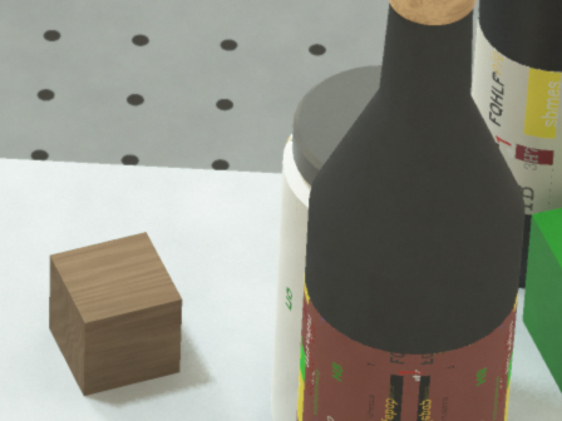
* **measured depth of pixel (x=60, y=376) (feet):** 7.5
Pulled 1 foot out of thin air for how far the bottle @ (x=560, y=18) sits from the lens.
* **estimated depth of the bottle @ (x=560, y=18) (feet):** 7.3
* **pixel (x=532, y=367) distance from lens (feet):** 7.5
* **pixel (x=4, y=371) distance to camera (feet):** 7.5
